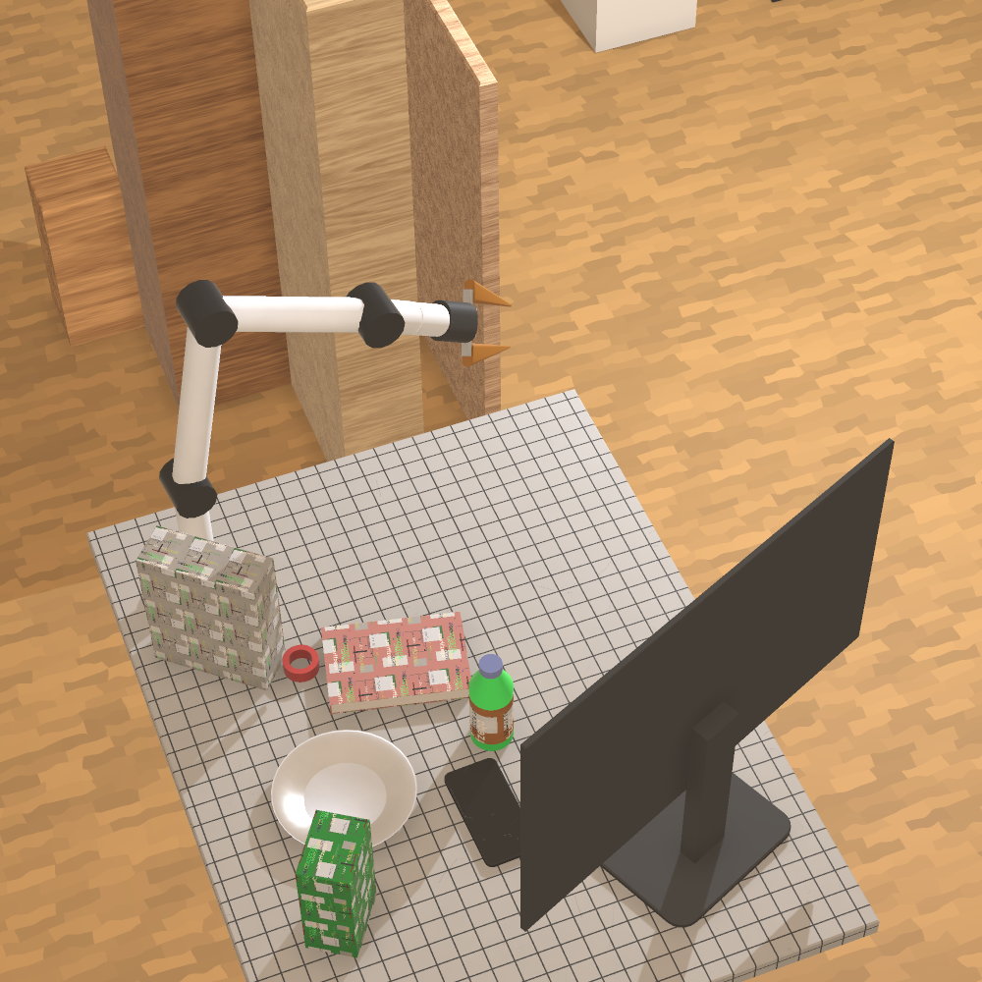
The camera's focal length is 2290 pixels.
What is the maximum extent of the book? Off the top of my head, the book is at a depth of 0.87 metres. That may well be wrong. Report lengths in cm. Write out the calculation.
Distance ≈ 307.3 cm
Edge pixels: (326, 670), (467, 654)
Span in pixels = sqrt((467 - 326)^2 + (670 - 654)^2) = 142 px
Actual span = distance * span in pixels / focal length = 307.3 * 142 / 2290 = 19.1 cm
